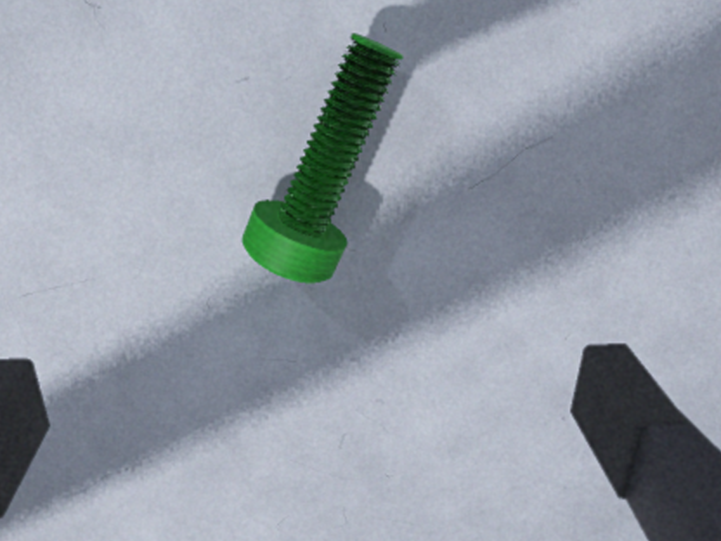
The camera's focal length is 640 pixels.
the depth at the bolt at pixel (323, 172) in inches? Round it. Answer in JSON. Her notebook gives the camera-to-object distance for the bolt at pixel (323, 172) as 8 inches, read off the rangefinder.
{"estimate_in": 8}
